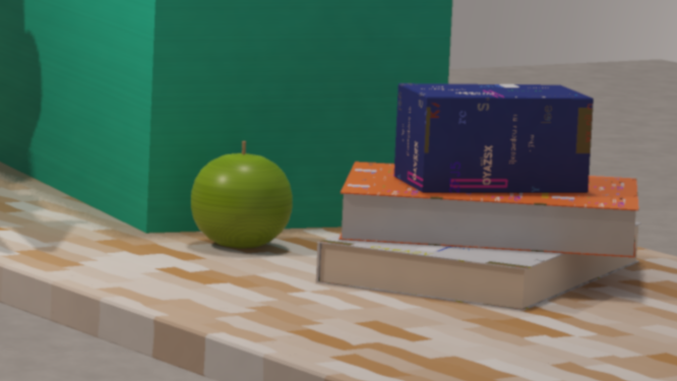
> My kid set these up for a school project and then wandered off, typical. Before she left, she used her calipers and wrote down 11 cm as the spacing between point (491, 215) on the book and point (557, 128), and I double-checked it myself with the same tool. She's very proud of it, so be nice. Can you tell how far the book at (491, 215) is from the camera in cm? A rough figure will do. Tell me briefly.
The depth of the book at (491, 215) is 299 cm.
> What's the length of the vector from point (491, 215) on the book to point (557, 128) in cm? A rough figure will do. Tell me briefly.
A straight line from point (491, 215) on the book to point (557, 128) would be 11 cm long.
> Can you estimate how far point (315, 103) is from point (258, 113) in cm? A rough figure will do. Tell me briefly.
From point (258, 113) to point (315, 103) it is 6 cm.
